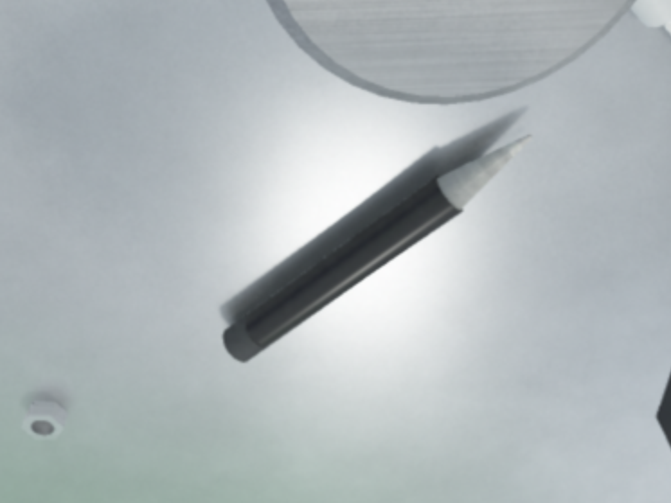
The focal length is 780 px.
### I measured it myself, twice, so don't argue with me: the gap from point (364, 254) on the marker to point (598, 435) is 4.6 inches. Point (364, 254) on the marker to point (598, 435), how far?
4.6 inches

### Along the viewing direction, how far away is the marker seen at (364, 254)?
7.6 inches

